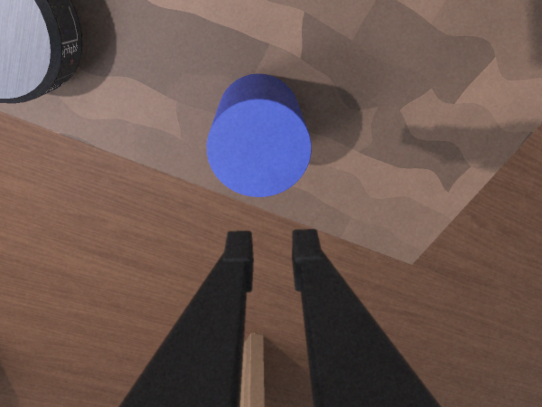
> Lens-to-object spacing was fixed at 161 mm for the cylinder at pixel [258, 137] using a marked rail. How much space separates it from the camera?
161 mm
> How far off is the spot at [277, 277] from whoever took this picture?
1219 mm
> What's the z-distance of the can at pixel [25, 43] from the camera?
160 mm
